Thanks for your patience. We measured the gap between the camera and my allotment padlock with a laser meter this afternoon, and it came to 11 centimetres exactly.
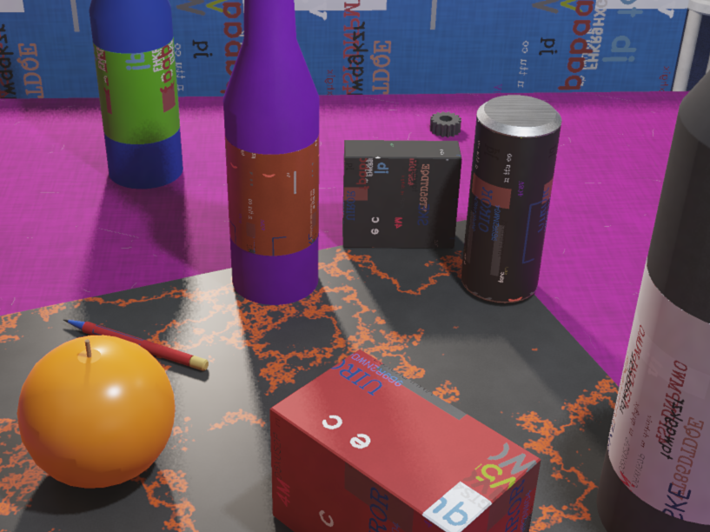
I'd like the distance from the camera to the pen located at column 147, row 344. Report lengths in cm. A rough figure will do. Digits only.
67
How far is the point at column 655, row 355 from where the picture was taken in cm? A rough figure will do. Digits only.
49
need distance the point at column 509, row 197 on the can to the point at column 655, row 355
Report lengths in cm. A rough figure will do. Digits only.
21
